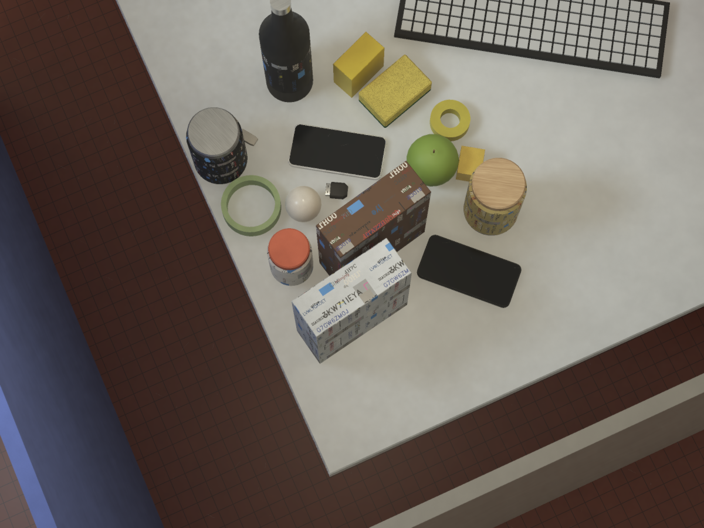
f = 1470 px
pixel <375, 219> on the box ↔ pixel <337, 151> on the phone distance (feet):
0.9
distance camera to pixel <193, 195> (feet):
9.9
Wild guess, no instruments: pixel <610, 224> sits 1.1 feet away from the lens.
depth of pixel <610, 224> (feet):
7.6
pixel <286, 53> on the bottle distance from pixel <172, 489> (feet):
3.4
